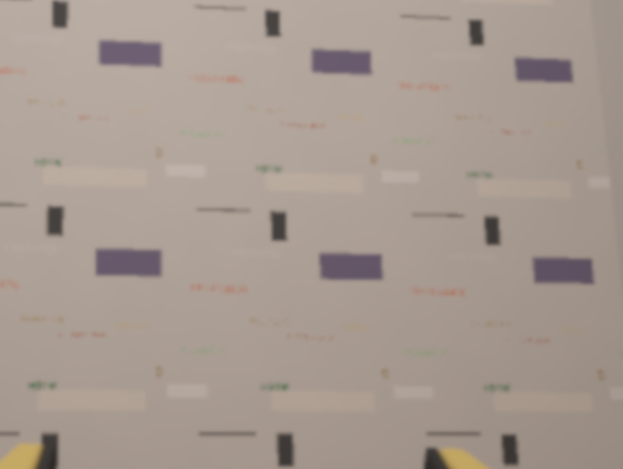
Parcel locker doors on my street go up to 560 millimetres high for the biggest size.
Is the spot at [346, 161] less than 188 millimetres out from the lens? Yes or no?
No.

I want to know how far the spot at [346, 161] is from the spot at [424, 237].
Approx. 33 millimetres.

